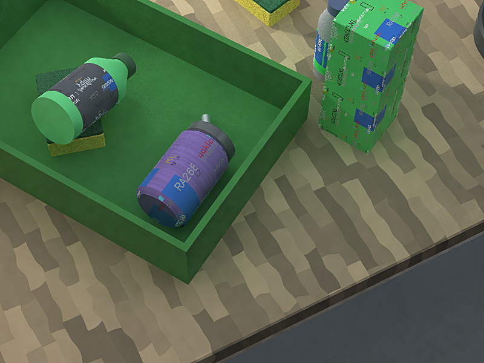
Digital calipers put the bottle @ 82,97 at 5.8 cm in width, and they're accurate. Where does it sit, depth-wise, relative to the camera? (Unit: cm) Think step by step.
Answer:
Real span ≈ 5.8 cm (given)
Endpoints: (70, 73), (102, 116)
Span in the image = √((102 − 70)² + (116 − 73)²) = 54 px
Focal length ≈ 1020 px
Distance = focal length × real span / span in the image = 1020 × 5.8 / 54 = 109.6 cm
